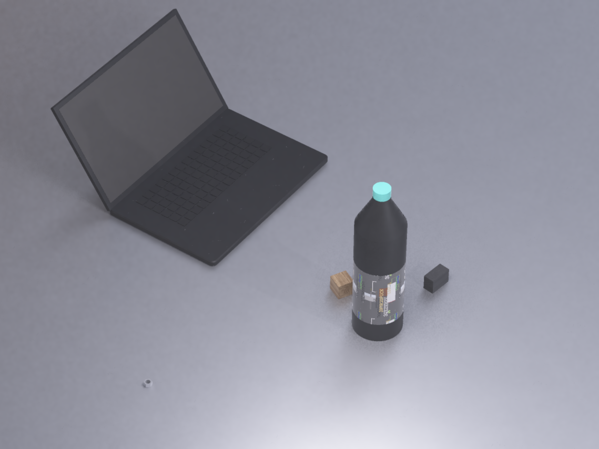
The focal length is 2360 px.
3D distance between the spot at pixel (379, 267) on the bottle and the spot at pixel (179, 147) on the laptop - 2 feet
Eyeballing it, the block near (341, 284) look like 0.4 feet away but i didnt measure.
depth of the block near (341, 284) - 13.3 feet
